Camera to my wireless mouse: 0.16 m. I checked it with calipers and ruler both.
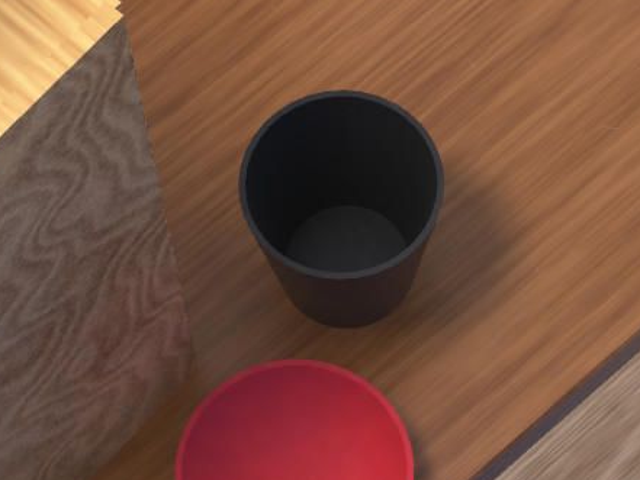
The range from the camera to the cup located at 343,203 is 1.5 m.
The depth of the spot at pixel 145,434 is 1.5 m.
